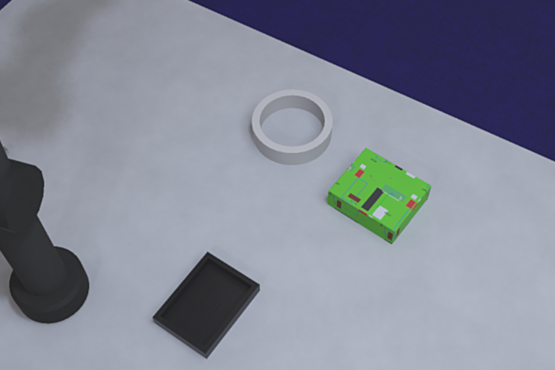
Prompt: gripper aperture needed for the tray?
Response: Around 93 mm.

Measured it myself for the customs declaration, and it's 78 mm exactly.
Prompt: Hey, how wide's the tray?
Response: 78 mm.

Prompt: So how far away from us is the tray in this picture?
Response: Around 648 mm.

